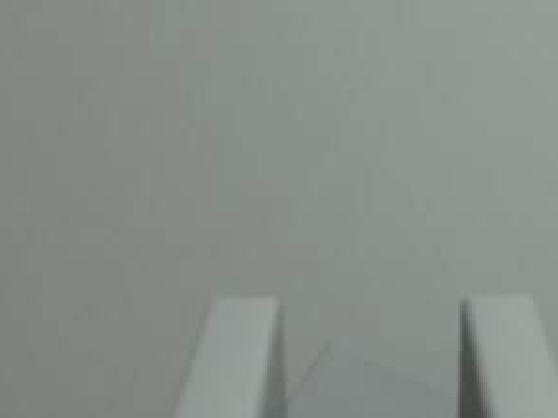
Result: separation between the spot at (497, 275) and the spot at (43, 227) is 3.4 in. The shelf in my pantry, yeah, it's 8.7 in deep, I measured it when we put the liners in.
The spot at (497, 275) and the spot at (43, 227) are 3.4 in apart.
